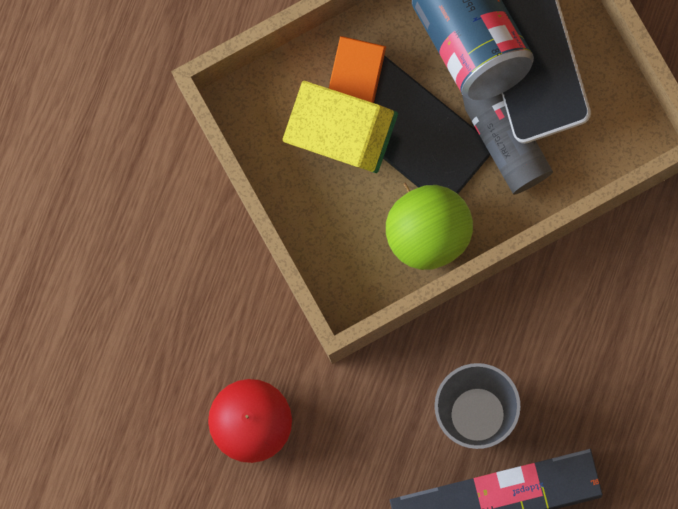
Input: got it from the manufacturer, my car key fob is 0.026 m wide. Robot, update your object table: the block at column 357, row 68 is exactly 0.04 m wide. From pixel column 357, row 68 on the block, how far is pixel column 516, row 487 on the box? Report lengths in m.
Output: 0.39 m
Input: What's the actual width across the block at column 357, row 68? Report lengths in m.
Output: 0.04 m
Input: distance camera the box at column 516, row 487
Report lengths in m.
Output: 2.81 m
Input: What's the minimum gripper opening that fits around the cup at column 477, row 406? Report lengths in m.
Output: 0.07 m
